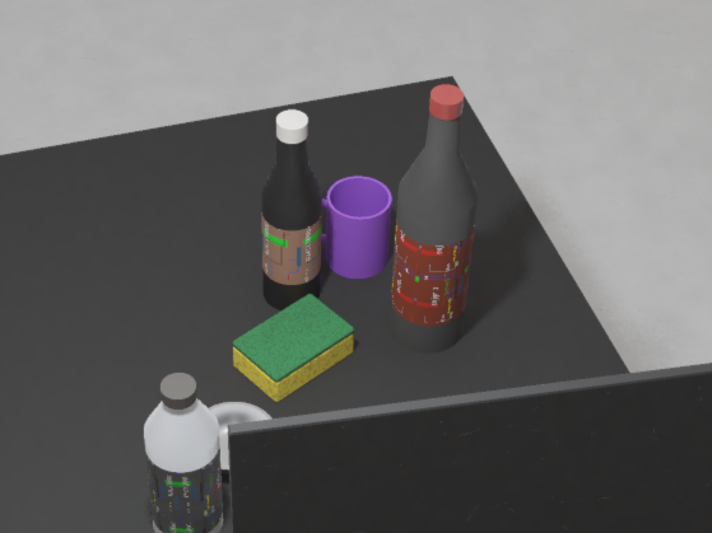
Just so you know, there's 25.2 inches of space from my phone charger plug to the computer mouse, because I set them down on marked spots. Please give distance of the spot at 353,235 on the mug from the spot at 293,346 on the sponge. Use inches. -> 5.8
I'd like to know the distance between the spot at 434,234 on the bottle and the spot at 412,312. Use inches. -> 4.4
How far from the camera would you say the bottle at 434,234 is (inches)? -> 58
